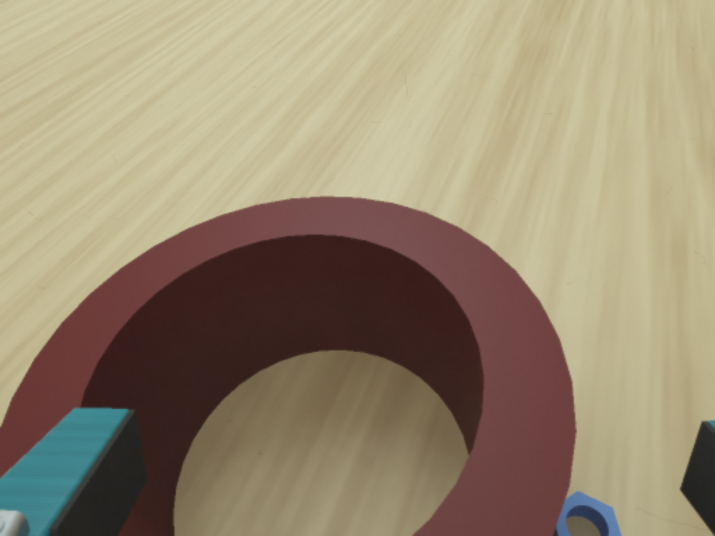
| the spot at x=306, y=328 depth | 14.9cm |
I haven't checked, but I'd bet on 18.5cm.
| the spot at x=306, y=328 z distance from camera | 14.9cm |
